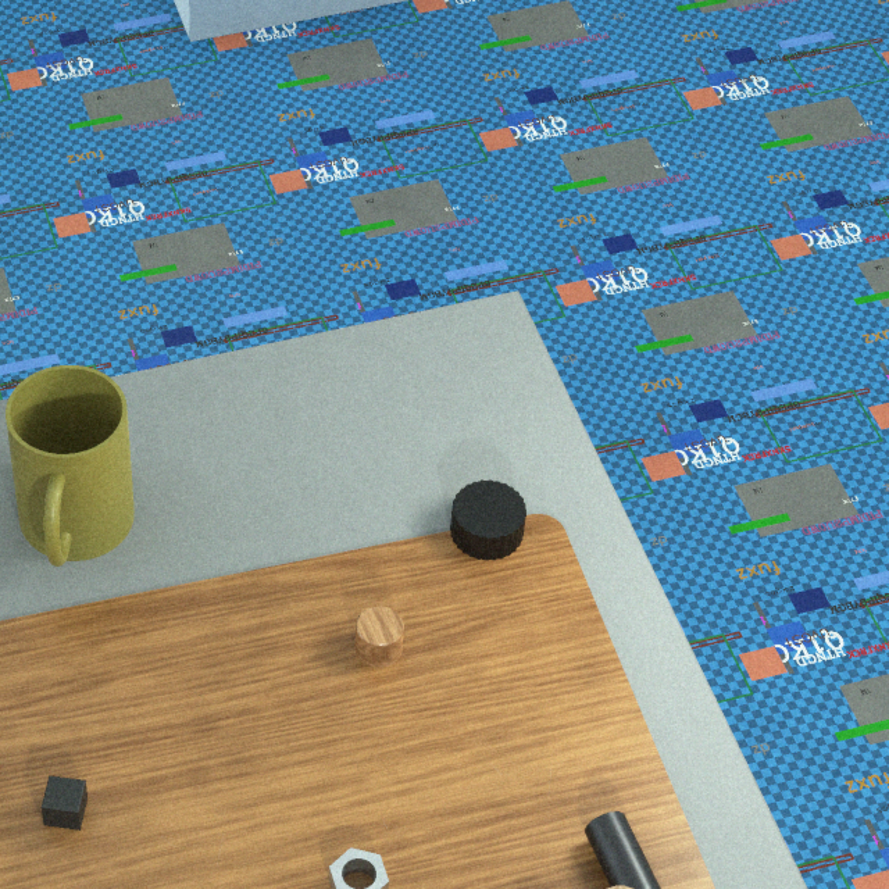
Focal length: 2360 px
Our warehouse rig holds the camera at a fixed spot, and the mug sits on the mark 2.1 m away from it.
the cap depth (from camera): 2.16 m
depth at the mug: 2.1 m
